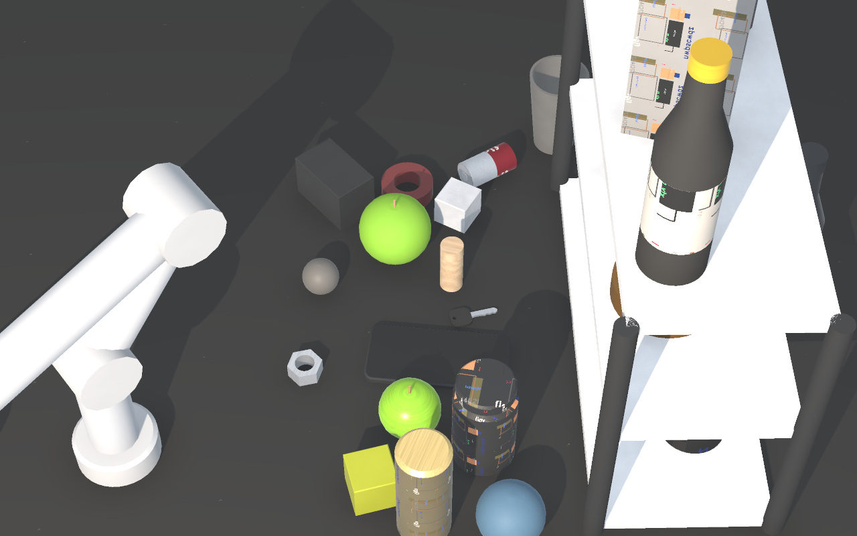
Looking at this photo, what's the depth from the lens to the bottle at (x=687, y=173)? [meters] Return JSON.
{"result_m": 1.144}
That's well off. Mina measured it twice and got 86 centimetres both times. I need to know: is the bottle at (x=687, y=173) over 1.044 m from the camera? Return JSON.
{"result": false}
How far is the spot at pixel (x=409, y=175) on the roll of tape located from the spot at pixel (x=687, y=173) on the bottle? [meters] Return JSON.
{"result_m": 0.486}
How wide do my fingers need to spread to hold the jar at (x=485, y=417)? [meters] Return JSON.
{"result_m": 0.046}
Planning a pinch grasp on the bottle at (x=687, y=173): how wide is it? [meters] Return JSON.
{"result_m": 0.044}
